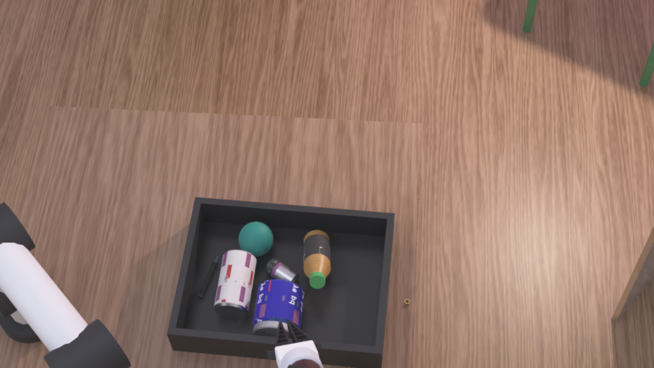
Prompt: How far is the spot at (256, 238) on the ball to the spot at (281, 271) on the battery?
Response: 8cm

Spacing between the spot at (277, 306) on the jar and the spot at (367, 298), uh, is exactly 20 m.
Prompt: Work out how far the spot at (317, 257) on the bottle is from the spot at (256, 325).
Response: 17cm

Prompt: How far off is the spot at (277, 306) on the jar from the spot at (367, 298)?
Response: 20 m can't be right. It looks like about 20cm.

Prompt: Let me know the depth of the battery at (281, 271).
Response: 211cm

